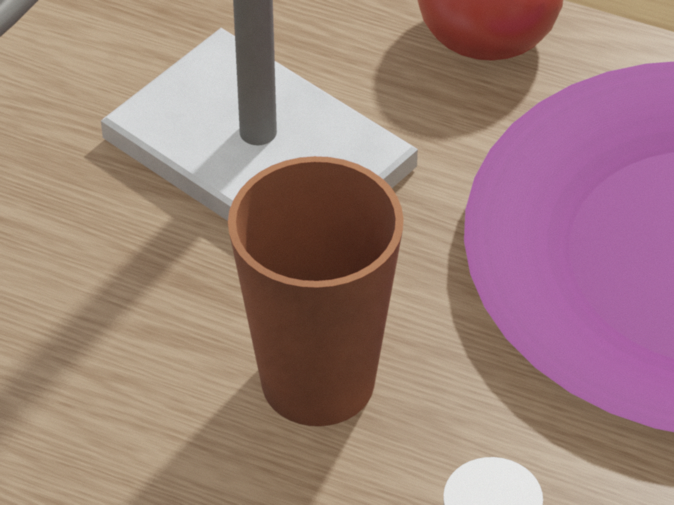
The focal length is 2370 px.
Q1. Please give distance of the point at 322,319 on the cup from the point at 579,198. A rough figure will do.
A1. Approximately 18 cm.

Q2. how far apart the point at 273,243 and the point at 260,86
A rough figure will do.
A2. Approximately 10 cm.

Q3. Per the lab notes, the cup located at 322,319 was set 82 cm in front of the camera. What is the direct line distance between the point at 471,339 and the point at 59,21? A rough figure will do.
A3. Approximately 25 cm.

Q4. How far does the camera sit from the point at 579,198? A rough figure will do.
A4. Approximately 95 cm.

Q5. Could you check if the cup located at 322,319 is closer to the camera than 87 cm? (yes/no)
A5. Yes.

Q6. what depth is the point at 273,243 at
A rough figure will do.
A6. Approximately 86 cm.

